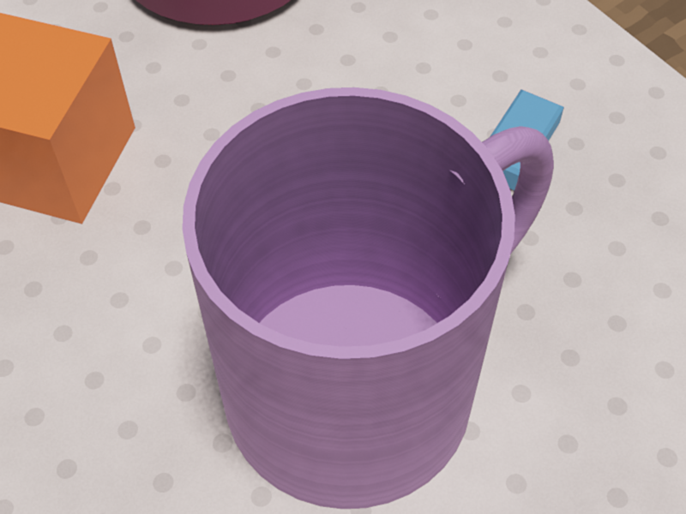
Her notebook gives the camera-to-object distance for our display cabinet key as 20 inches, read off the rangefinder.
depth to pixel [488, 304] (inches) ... 9.3
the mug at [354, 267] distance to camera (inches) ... 13.3
